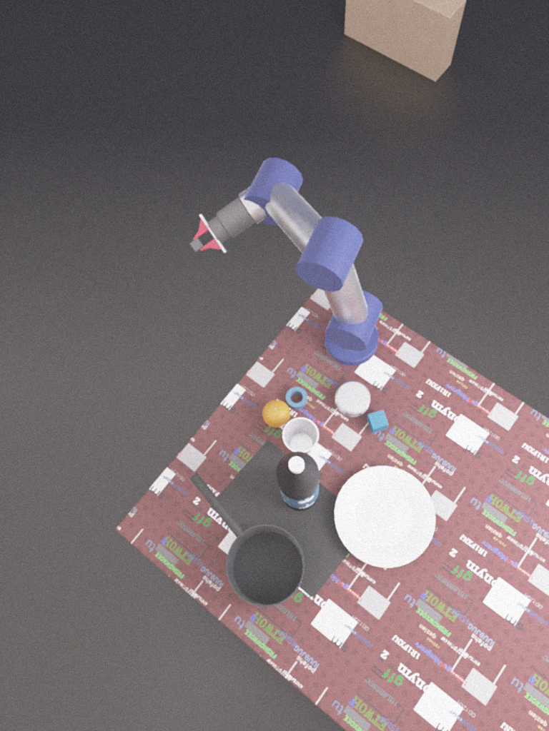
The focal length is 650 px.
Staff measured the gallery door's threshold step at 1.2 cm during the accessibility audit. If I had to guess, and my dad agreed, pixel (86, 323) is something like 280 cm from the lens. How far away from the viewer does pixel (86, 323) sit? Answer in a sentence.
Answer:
That's 261 cm.
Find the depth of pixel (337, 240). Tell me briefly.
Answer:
Estimated at 127 cm.
